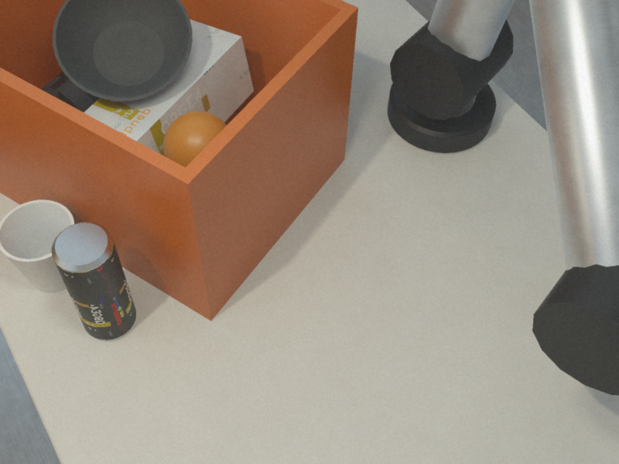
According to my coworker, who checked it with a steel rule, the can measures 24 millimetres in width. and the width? 24 millimetres
